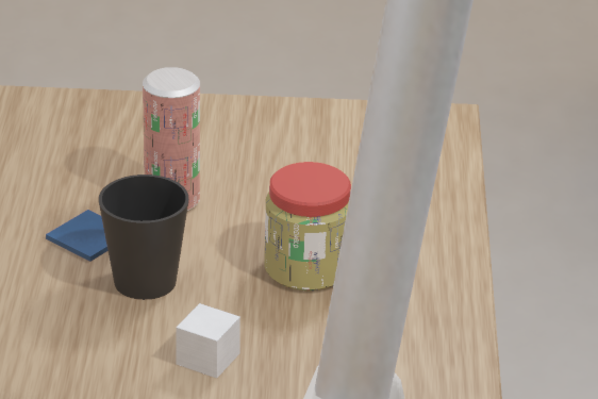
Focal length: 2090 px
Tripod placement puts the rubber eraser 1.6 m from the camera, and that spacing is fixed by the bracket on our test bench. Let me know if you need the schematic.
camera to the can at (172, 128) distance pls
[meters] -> Around 1.93 m.
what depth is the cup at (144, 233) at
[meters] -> Around 1.81 m.
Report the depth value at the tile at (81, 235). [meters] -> Around 1.94 m.
